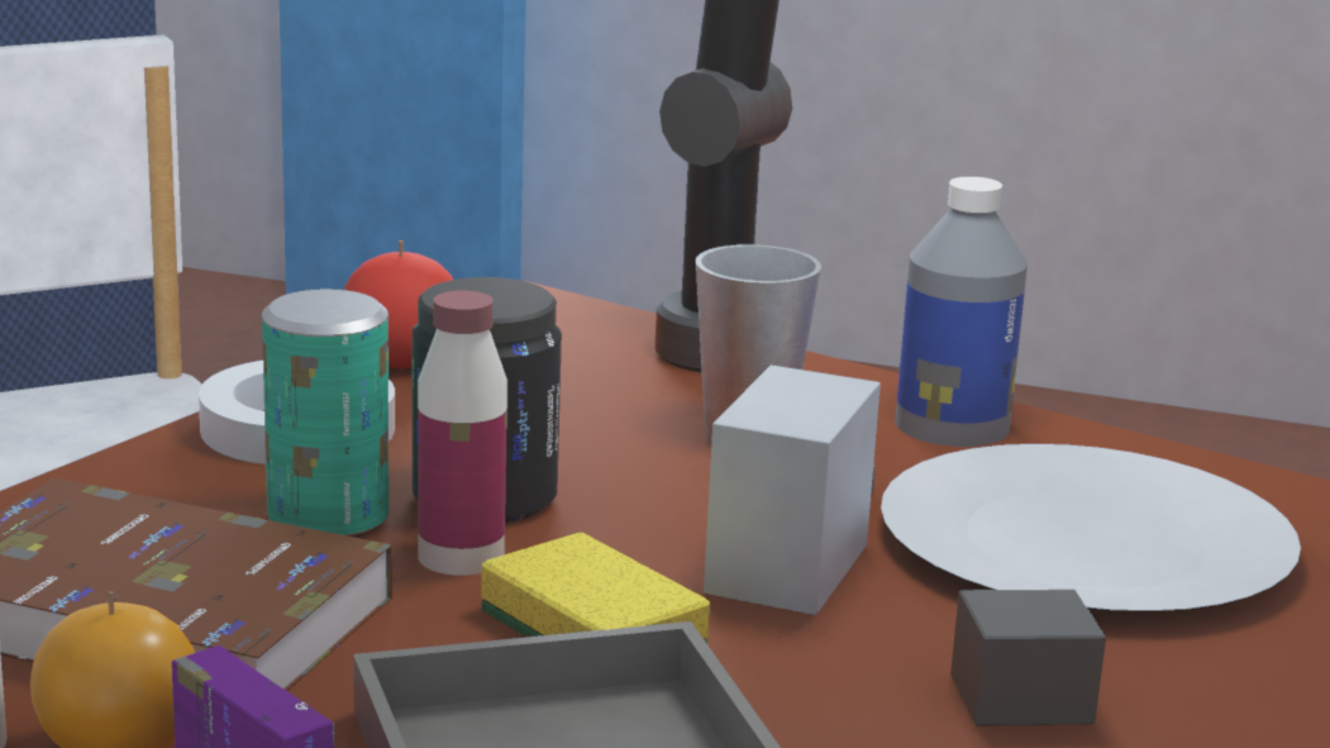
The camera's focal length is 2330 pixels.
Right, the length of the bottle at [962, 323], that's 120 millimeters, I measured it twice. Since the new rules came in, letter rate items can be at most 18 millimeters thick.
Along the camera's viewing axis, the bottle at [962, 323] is 1030 millimeters out.
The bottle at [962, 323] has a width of 51 millimeters.
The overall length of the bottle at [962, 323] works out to 120 millimeters.
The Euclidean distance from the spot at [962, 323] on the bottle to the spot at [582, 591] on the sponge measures 268 millimeters.
